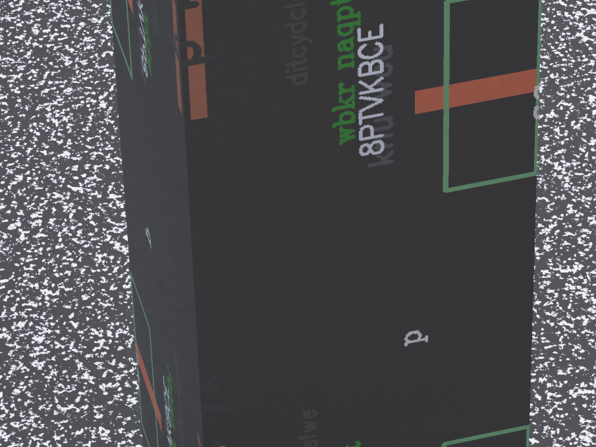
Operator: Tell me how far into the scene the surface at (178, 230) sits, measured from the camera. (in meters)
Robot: Looks like 0.704 m.
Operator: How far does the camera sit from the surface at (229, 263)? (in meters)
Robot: The surface at (229, 263) sits about 0.697 m away.
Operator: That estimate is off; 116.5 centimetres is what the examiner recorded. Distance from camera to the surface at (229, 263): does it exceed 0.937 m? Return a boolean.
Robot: True
